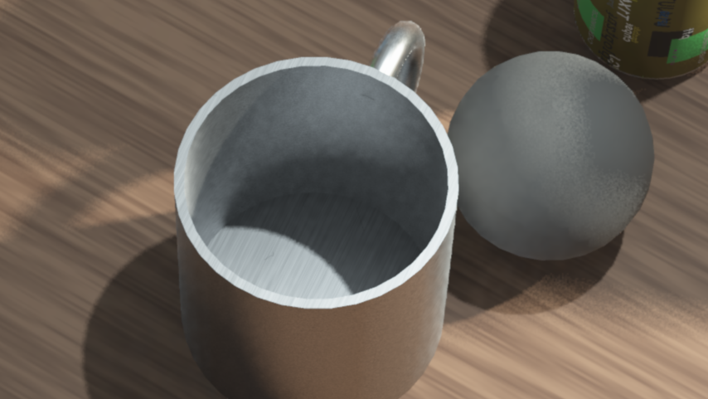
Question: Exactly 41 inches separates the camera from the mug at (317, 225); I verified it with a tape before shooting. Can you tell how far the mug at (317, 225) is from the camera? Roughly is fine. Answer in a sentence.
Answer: It's 41 inches away.

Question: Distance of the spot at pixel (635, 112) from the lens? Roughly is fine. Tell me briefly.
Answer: 40 inches.

